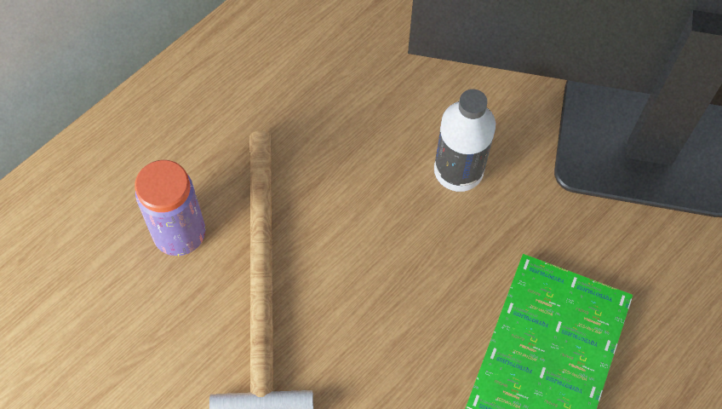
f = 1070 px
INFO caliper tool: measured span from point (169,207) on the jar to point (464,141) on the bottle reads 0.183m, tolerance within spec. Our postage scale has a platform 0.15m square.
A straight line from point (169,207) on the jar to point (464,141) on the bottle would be 0.183m long.
